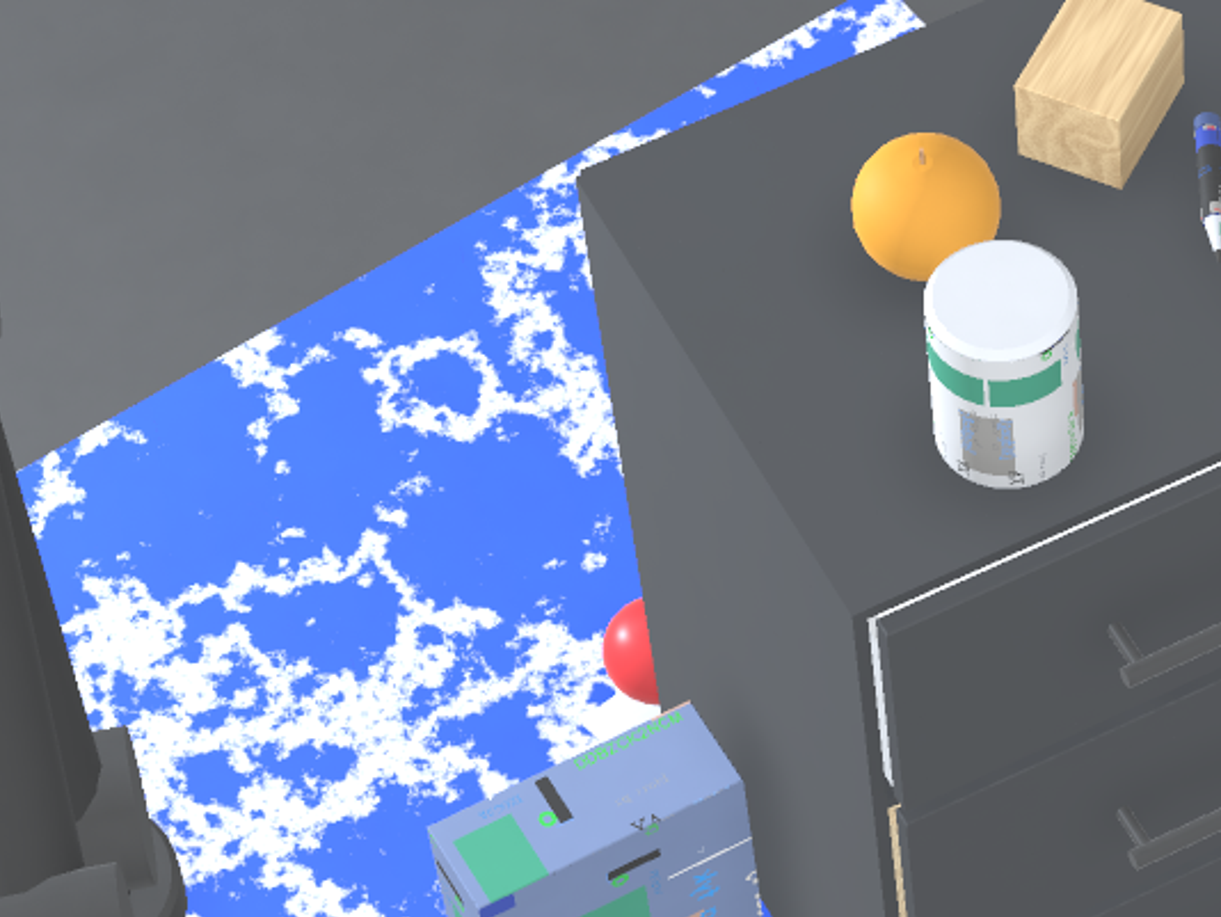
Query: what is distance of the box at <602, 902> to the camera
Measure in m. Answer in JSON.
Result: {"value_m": 3.23}
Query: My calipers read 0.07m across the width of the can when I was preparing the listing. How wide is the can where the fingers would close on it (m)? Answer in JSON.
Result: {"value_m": 0.07}
